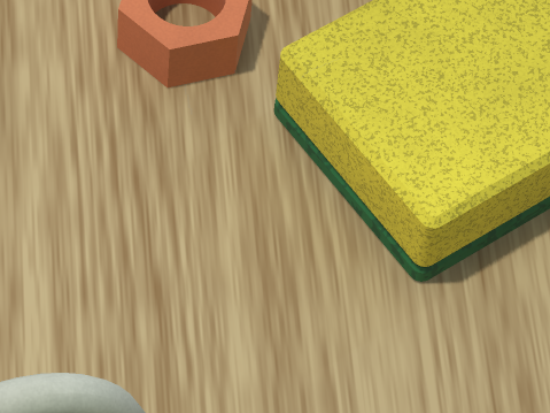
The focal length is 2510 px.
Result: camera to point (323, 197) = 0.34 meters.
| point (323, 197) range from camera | 0.34 meters |
